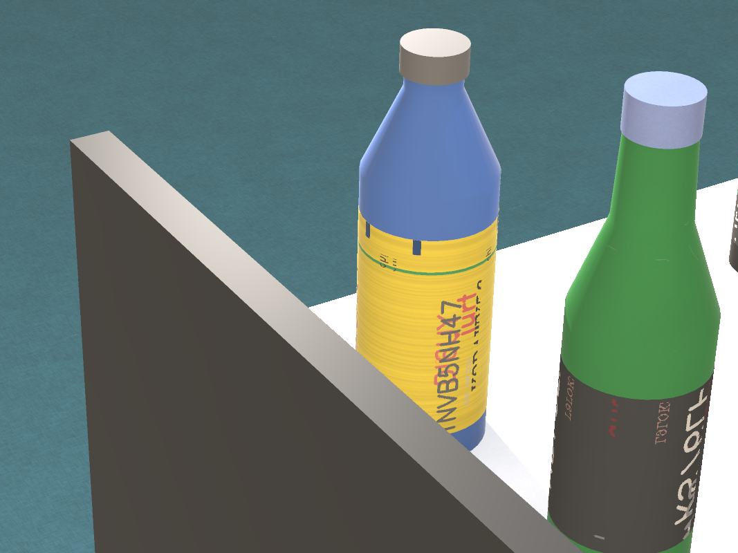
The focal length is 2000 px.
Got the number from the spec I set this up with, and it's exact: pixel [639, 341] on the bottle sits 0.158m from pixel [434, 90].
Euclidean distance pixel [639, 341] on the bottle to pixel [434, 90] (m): 0.158
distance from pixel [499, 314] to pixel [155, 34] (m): 2.595
